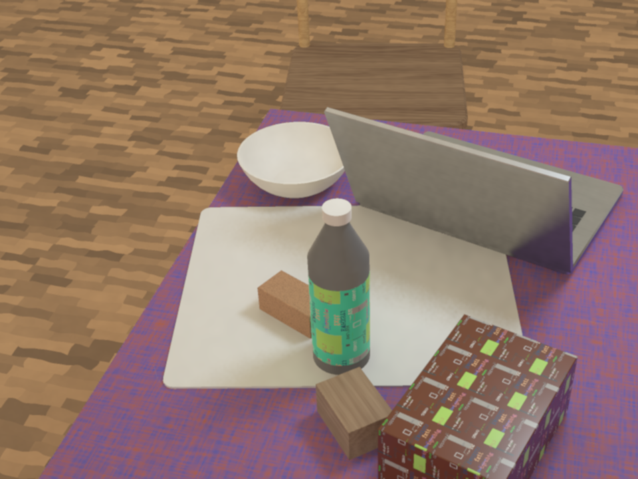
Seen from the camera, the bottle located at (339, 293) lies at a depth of 0.959 m.
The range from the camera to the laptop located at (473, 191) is 1.107 m.
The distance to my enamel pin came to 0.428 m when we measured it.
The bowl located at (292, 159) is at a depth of 1.383 m.
